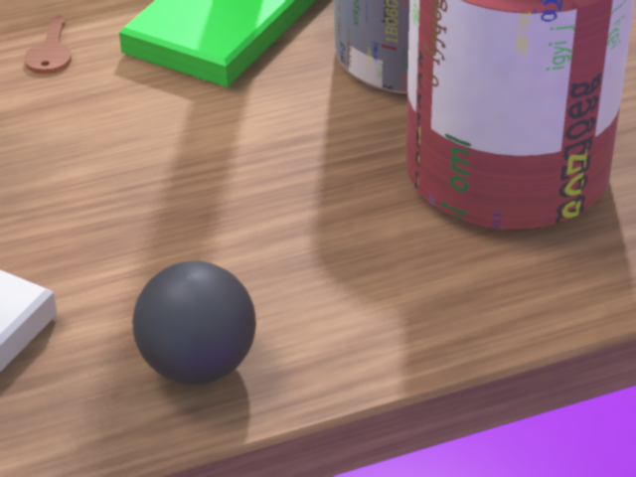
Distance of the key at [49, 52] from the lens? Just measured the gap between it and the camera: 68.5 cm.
68.5 cm.

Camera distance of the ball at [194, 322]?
Approximately 50.6 cm.

